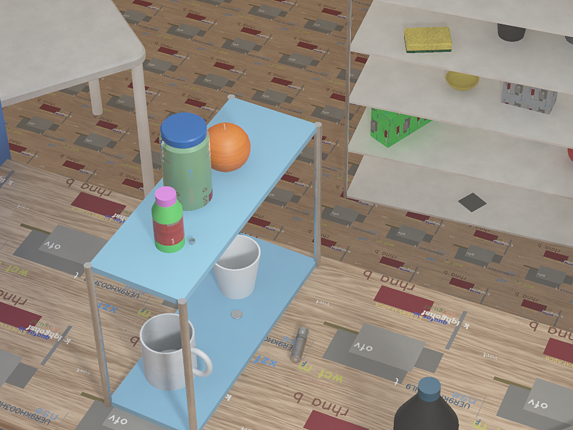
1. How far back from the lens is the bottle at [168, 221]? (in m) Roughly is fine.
The camera is 2.1 metres from the bottle at [168, 221].
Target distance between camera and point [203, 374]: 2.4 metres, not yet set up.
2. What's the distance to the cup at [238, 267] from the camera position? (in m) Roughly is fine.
The depth is 2.5 metres.
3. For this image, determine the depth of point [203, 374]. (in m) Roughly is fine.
It's roughly 2.3 metres from the lens.
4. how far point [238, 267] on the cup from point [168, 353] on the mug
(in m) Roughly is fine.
approx 0.3 metres
